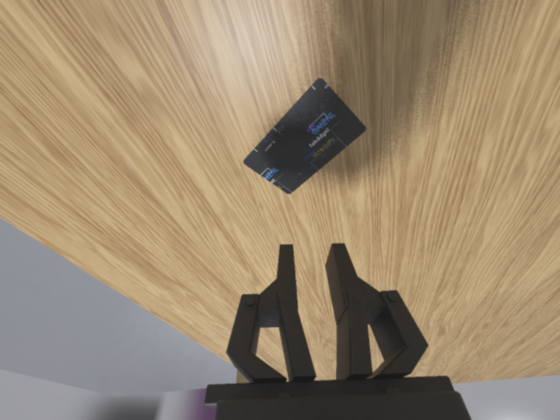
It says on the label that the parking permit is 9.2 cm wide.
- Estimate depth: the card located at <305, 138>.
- ~18.4 cm.
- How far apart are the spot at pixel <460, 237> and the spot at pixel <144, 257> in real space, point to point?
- ~36.9 cm.
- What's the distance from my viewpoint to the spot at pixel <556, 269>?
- ~32.6 cm.
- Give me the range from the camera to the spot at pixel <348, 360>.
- ~8.7 cm.
